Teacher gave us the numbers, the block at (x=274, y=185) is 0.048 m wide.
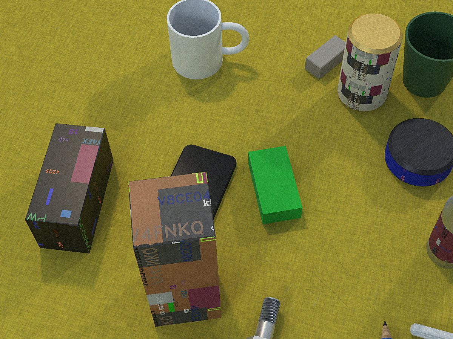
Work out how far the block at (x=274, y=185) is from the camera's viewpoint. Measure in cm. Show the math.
Real size = 4.8 cm (as stated)
Edge pixels: (254, 189), (294, 180)
Size in pixels = sqrt((294 - 254)**2 + (189 - 180)**2) = 41 px
Focal length ~ 740 px
Depth = focal length * real size / size in pixels = 740 * 4.8 / 41 = 86.6 cm
